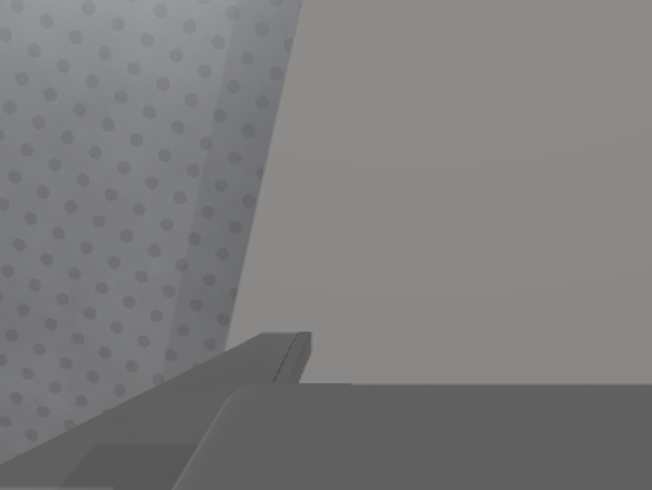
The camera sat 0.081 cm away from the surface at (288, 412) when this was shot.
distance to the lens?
I think there's been a mix-up: it looks like 0.081 meters, not 0.081 cm.
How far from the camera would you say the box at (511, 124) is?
0.373 meters
